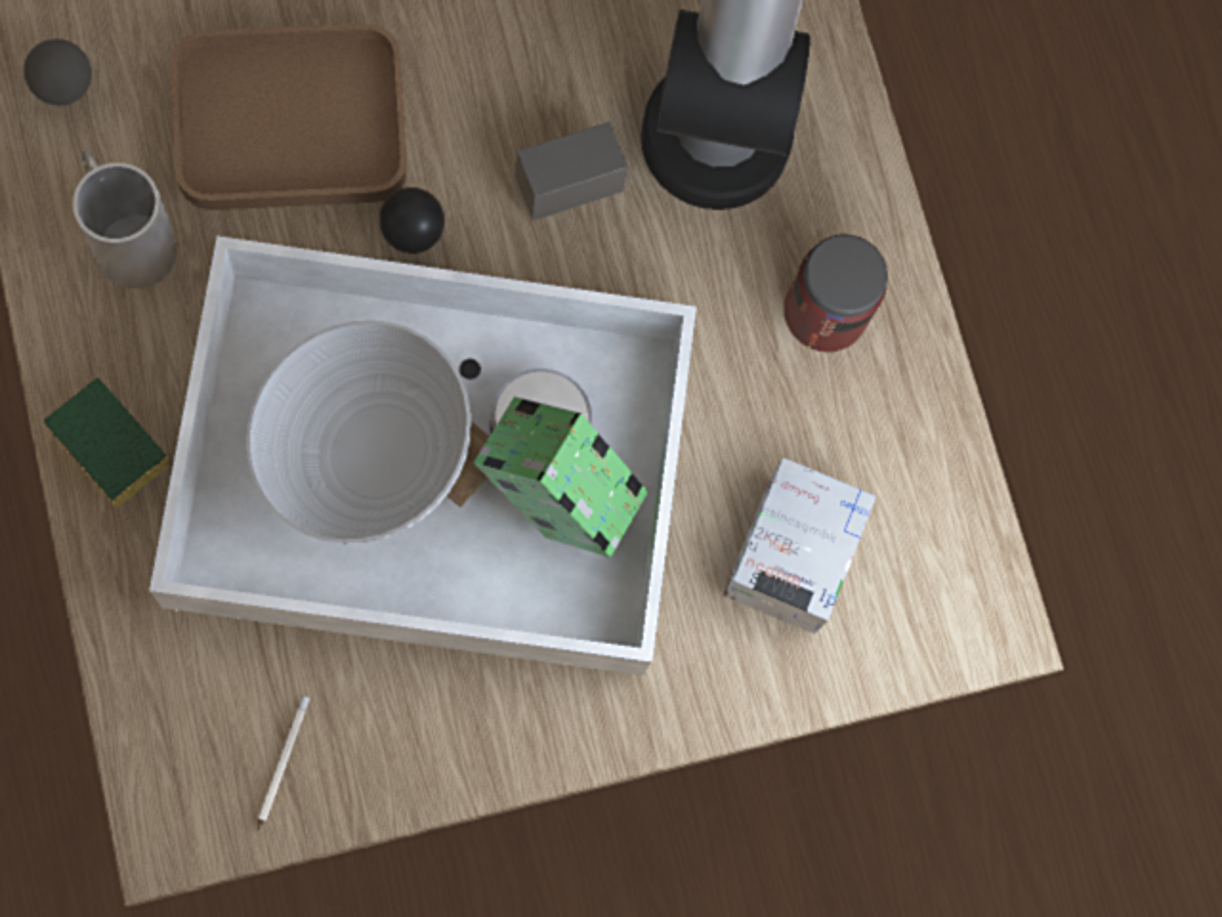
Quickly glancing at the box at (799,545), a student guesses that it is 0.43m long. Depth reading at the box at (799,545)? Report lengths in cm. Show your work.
Real size ≈ 12.5 cm
Endpoints: (771, 616), (828, 476)
Size in the image = √((828 - 771)² + (616 - 476)²) = 151 px
Focal length ≈ 2070 px
Depth = focal length · real size / size in the image = 2070 · 12.5 / 151 = 171.4 cm
